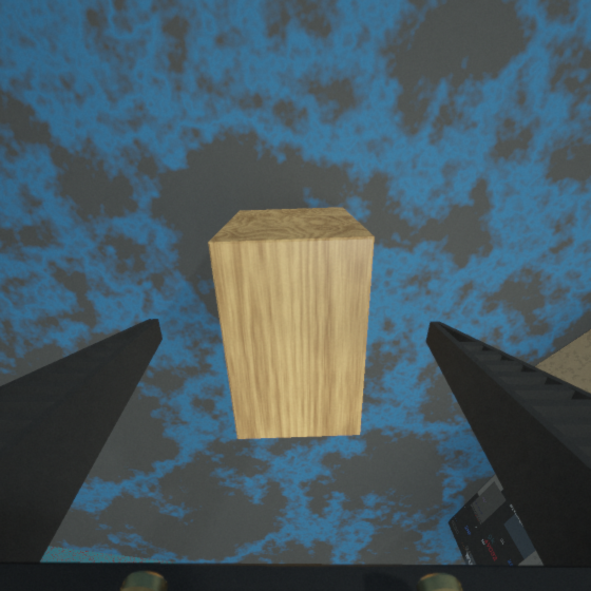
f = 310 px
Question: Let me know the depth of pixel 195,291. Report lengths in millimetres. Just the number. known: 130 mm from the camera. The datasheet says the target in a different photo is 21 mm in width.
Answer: 130

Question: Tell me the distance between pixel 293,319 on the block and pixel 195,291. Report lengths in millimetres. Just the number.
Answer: 65

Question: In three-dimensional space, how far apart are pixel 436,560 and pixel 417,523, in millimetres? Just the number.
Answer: 47

